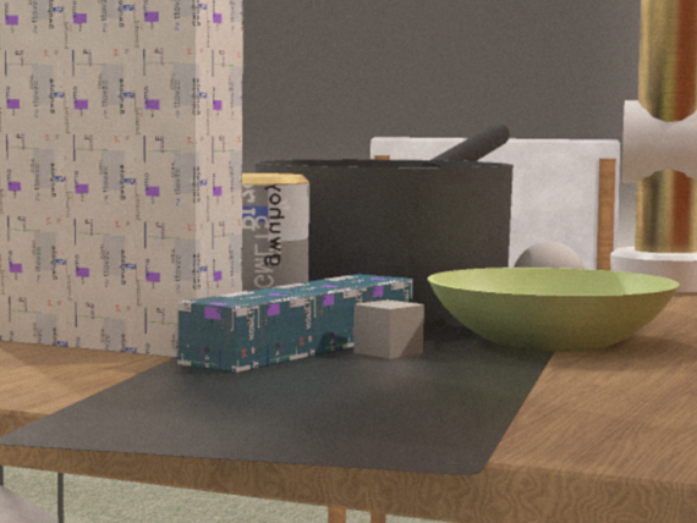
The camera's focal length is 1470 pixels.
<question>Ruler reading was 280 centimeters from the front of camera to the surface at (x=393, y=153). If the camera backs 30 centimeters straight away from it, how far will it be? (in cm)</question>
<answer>310 centimeters</answer>
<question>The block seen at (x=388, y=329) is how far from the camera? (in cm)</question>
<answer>102.6 centimeters</answer>
